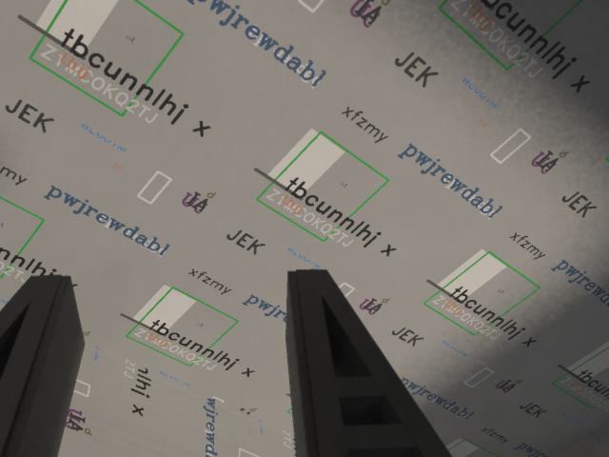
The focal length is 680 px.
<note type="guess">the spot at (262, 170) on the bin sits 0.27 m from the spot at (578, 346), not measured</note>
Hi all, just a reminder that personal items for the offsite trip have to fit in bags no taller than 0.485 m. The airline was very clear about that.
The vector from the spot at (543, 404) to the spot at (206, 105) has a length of 0.142 m.
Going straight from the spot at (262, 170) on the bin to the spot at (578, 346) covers 0.108 m.
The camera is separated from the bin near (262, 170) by 0.149 m.
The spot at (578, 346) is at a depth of 0.195 m.
